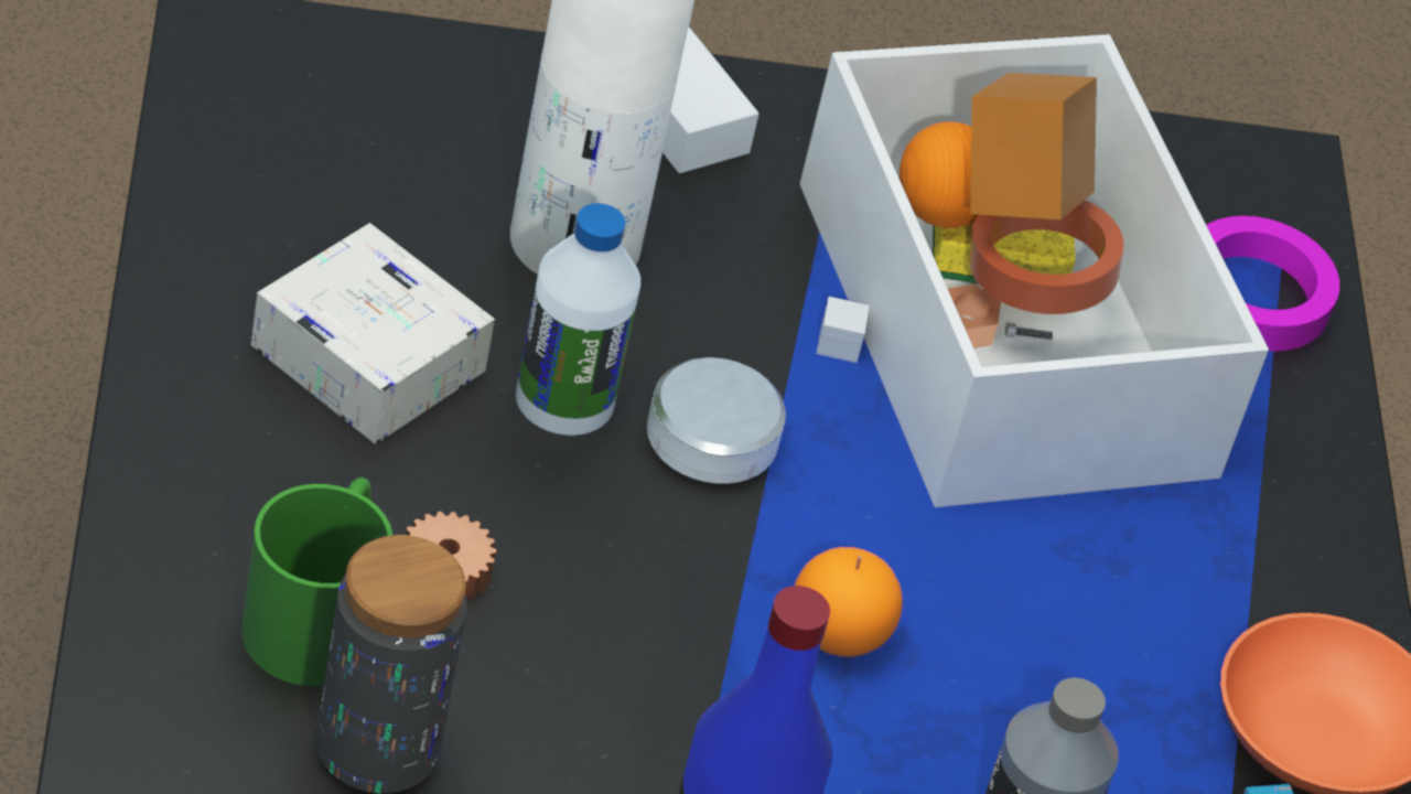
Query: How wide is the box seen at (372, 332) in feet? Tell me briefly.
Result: 0.4 ft wide.
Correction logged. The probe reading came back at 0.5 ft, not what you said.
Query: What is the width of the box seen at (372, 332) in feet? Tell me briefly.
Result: You said it's 0.5 ft.
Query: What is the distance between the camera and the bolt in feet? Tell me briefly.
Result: 10.9 ft.
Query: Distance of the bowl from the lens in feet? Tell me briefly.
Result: 10.1 ft.
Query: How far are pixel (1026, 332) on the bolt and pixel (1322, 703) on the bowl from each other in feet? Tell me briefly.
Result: It comes to 1.3 ft.
